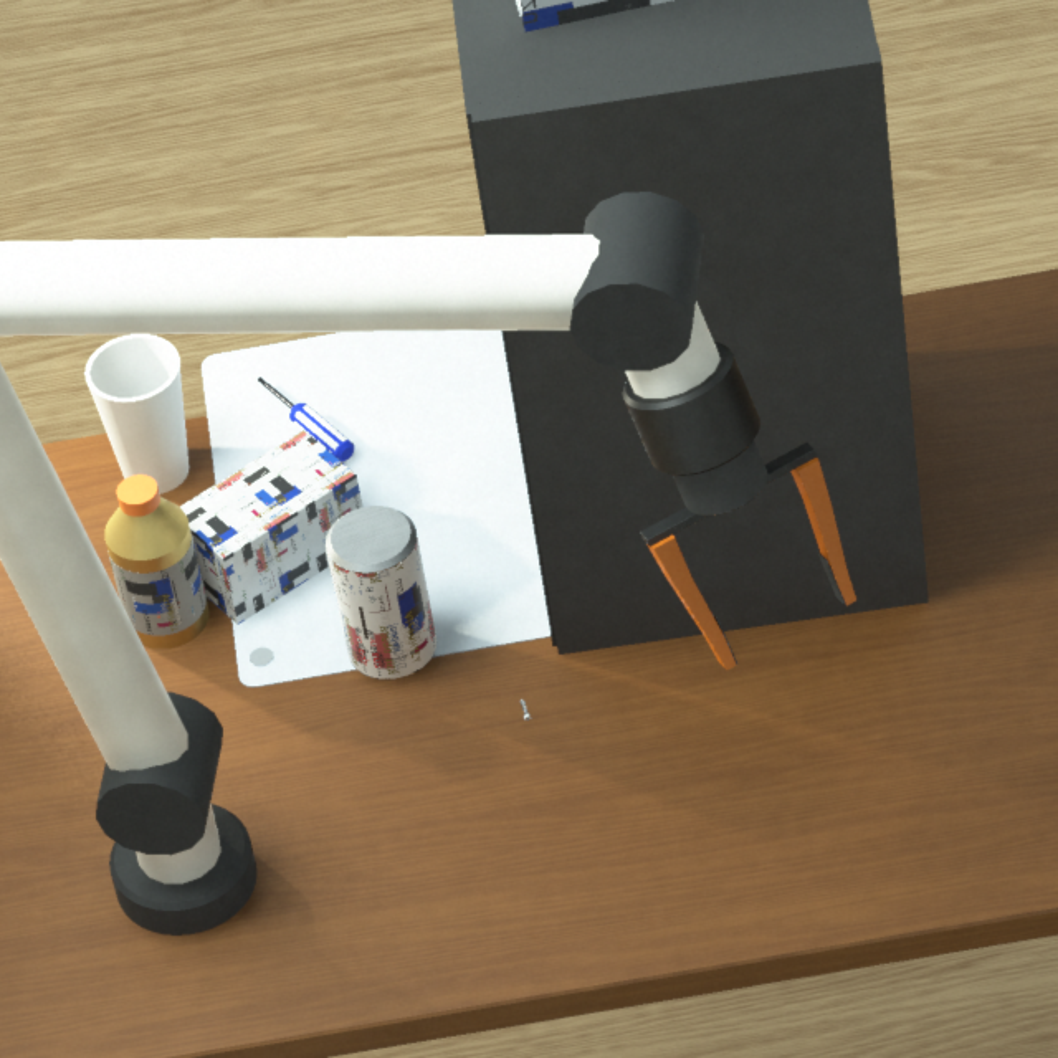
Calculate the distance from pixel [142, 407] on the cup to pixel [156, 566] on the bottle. 15 centimeters
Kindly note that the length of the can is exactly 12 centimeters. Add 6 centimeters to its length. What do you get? 18 centimeters
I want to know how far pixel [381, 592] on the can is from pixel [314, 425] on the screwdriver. 25 centimeters
